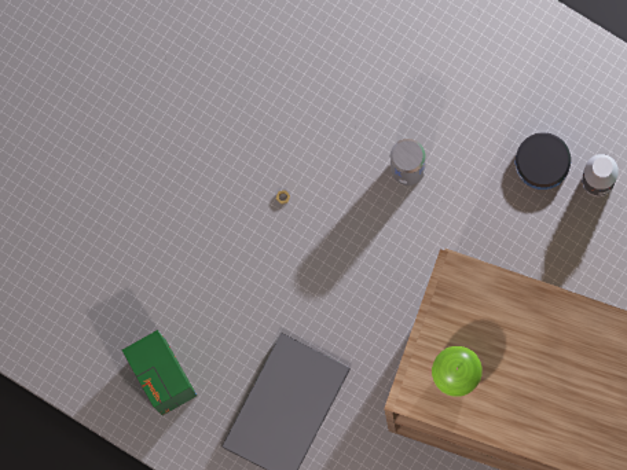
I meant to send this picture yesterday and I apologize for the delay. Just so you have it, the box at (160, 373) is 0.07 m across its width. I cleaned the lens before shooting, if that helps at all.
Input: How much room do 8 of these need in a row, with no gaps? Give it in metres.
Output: 0.56 m
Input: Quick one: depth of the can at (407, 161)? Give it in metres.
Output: Approx. 5.41 m
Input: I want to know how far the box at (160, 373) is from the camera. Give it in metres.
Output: Approx. 5.35 m
